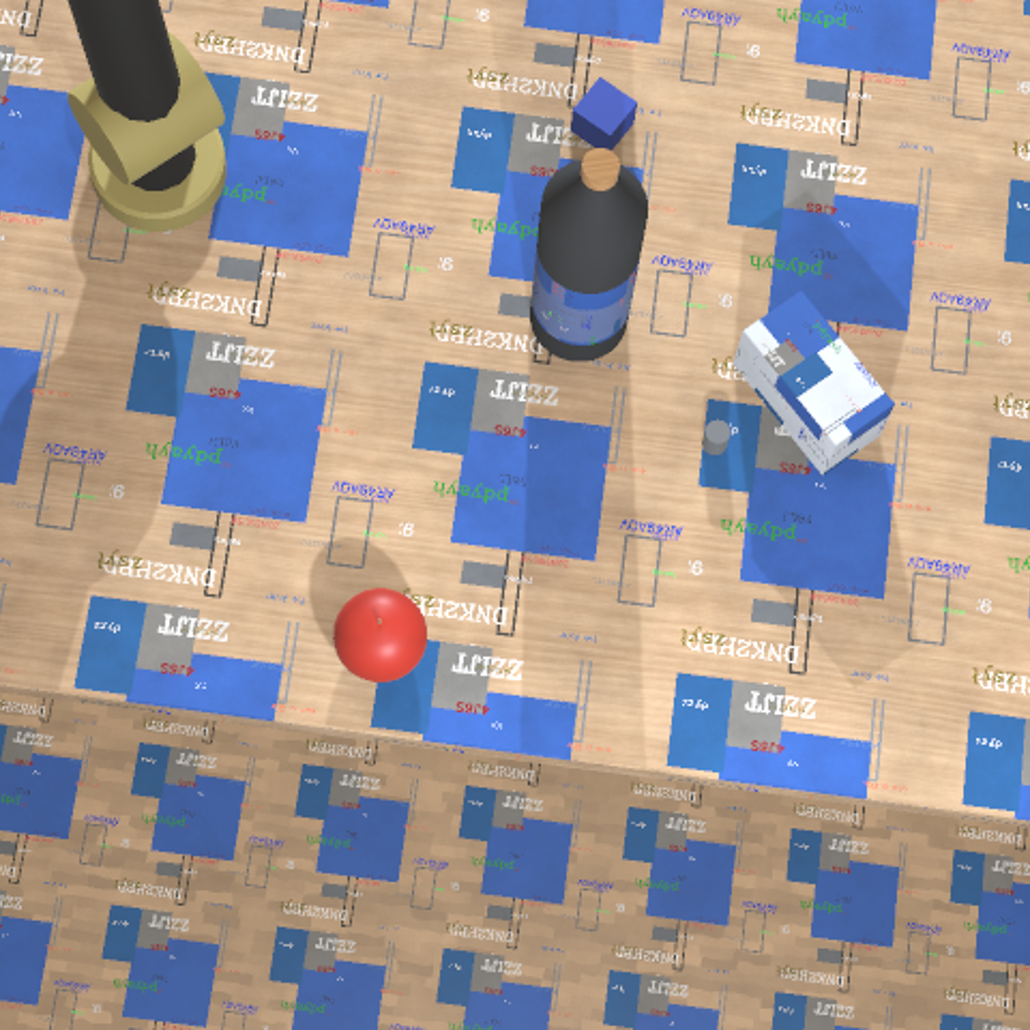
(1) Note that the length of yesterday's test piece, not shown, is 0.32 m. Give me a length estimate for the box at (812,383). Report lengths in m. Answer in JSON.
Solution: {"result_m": 0.14}
